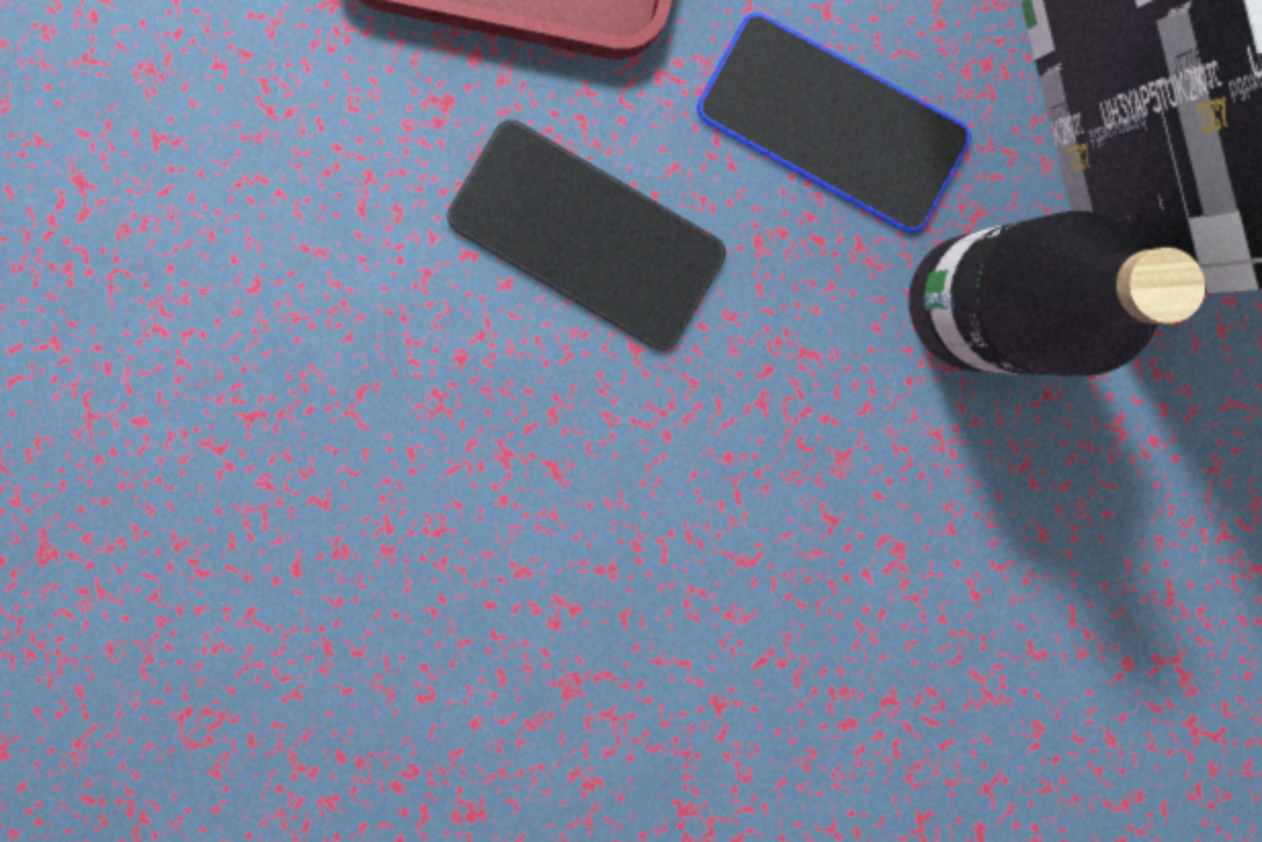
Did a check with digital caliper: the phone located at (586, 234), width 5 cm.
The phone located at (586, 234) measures 5 cm across.
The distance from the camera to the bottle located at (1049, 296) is 65 cm.
